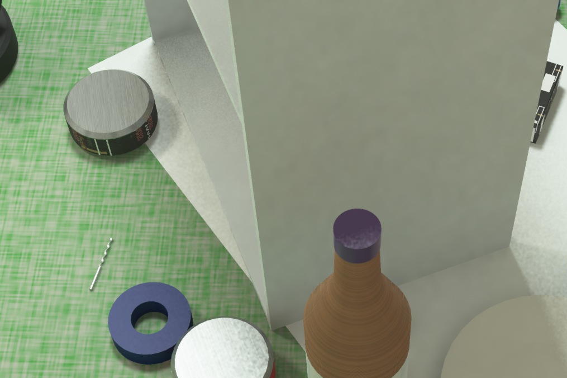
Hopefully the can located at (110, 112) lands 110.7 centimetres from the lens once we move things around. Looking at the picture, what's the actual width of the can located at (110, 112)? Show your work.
Distance ≈ 111.5 cm
Edge pixels: (67, 123), (154, 101)
Apparent span = √((154 − 67)² + (123 − 101)²) = 90 px
Focal length ≈ 1180 px
True span = distance × apparent span / focal length = 111.5 × 90 / 1180 = 8.5 cm
